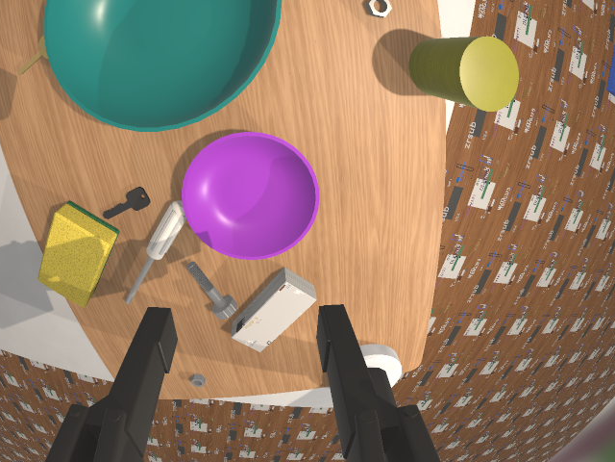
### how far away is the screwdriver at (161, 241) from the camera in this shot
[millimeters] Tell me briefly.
Roughly 273 mm from the viewpoint.

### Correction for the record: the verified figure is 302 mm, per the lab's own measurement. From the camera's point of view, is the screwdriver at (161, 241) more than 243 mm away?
yep

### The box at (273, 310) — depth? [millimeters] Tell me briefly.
The depth is 343 mm.

